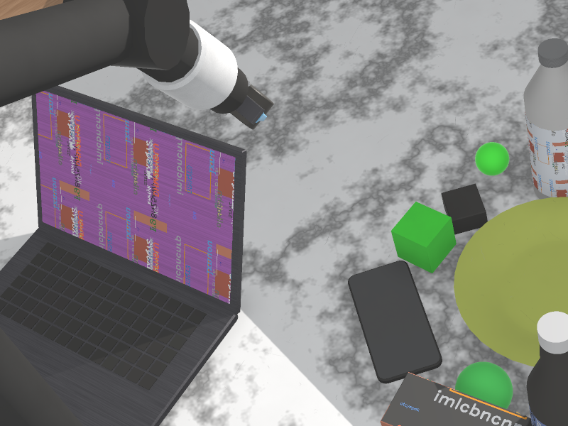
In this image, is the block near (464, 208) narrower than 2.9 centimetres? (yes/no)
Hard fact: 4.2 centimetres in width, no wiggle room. no
